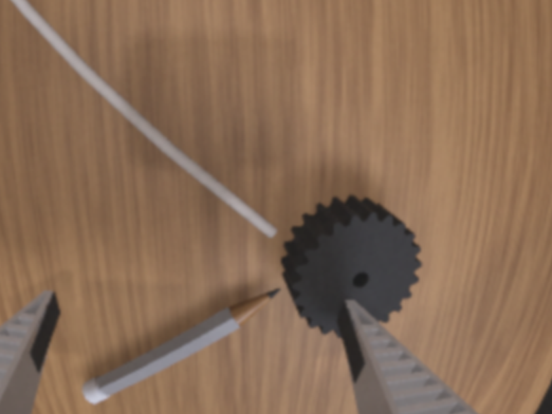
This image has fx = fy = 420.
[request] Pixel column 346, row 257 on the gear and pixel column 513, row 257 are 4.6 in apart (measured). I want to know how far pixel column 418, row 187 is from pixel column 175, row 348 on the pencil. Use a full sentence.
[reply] The vector from pixel column 175, row 348 on the pencil to pixel column 418, row 187 has a length of 4.9 in.
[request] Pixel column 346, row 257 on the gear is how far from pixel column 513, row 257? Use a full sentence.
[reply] The straight-line distance between pixel column 346, row 257 on the gear and pixel column 513, row 257 is 4.6 in.
